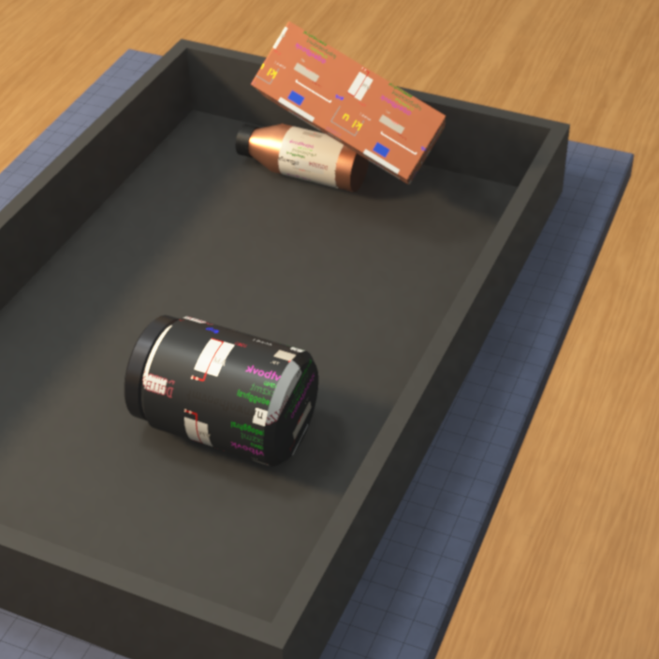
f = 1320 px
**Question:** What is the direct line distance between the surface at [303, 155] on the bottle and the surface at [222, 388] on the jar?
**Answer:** 34.9 cm

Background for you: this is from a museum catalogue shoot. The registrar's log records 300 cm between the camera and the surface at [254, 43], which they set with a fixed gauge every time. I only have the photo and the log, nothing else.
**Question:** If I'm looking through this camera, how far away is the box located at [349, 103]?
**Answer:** 102.5 cm

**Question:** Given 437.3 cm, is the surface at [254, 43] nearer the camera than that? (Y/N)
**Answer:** Y

